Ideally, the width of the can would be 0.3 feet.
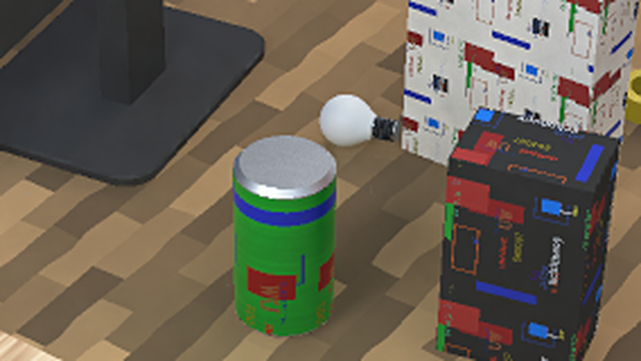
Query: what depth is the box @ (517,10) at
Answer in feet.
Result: It's 4.8 feet away.
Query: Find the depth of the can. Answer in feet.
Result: About 4.5 feet from the camera.
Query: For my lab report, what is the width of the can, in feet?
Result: 0.2 feet wide.
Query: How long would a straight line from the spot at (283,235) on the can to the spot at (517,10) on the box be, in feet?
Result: Around 0.8 feet, point to point.
